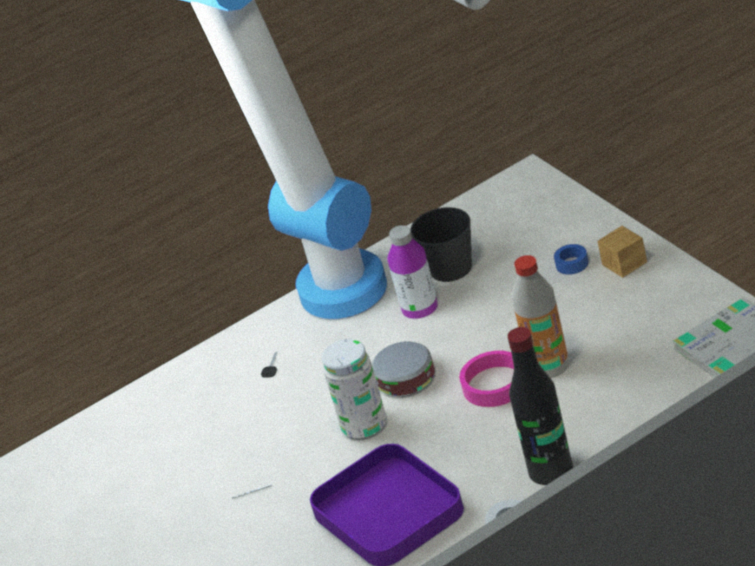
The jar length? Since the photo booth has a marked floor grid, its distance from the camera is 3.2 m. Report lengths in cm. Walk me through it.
Distance ≈ 320.0 cm (given)
Endpoints: (339, 340), (367, 436)
Size in pixels = √((367 - 339)² + (436 - 340)²) = 100 px
Focal length ≈ 2370 px
True size = distance × size in pixels / focal length = 320.0 × 100 / 2370 = 13.5 cm
